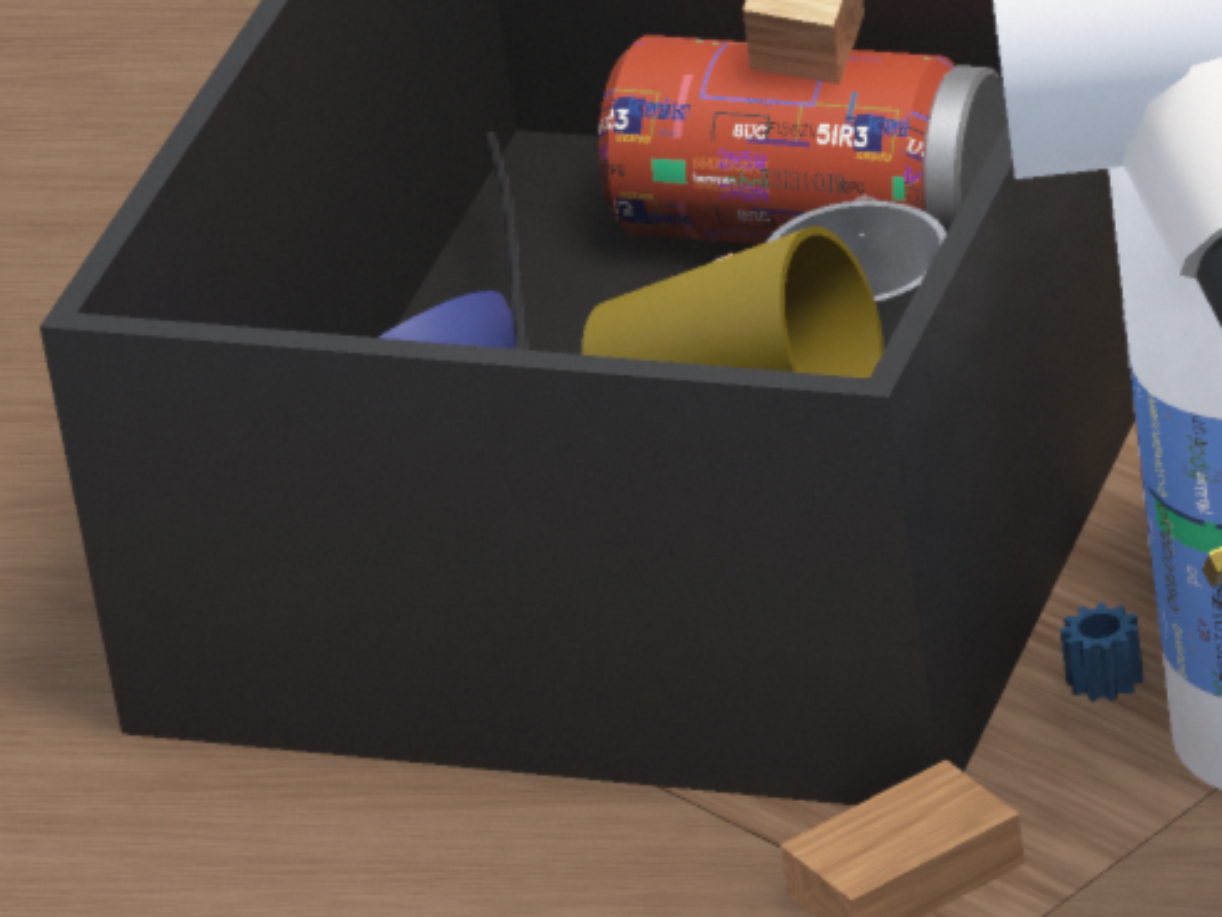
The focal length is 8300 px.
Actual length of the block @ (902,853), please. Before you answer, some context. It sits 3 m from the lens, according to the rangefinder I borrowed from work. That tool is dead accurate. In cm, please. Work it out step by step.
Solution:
Depth ≈ 300.0 cm (your figure)
Endpoints: (803, 906), (1001, 803)
Span in the image = sqrt((1001 - 803)^2 + (906 - 803)^2) = 223 px
Real span = depth * span in the image / focal length = 300.0 * 223 / 8300 = 8.1 cm
